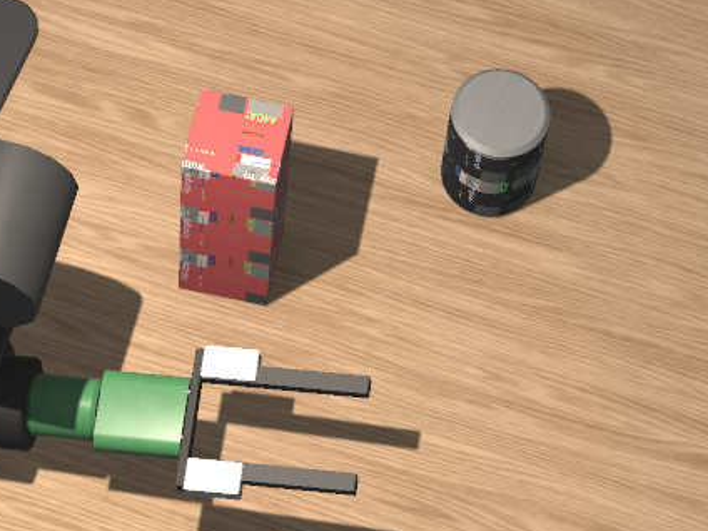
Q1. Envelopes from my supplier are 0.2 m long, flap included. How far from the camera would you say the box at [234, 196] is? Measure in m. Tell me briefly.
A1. The box at [234, 196] sits about 2.51 m away.

